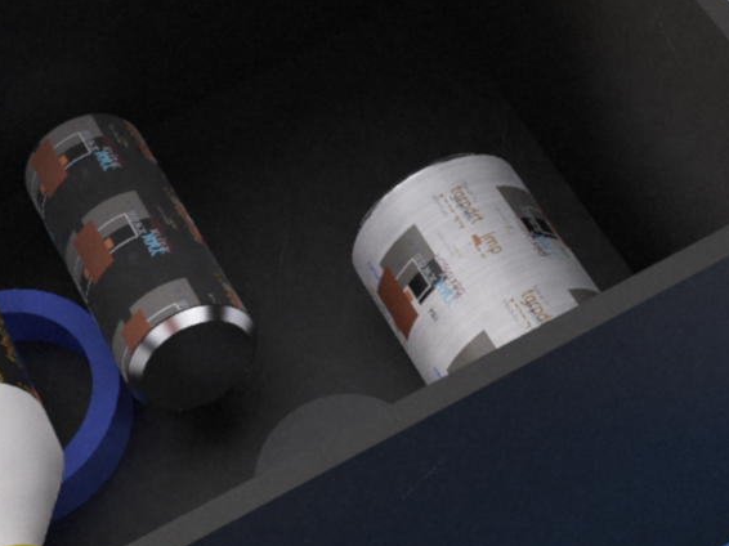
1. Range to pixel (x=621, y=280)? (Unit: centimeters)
roughly 75.4 cm
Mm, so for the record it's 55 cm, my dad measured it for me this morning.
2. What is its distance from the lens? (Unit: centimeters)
55 cm
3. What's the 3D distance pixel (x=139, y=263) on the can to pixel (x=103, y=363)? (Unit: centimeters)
roughly 4 cm
